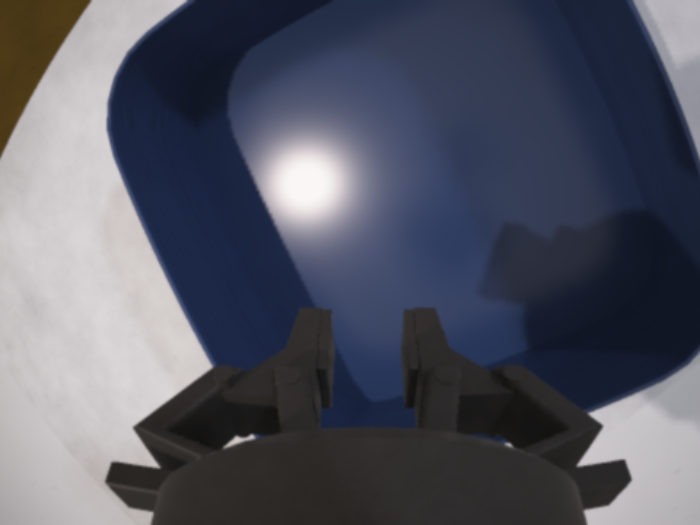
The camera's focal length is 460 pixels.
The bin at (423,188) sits 23.2 cm from the camera.
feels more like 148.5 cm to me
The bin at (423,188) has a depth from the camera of 23.2 cm.
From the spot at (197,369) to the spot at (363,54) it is 22.2 cm.
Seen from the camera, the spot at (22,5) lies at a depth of 41.5 cm.
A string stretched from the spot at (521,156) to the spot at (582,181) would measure 3.5 cm.
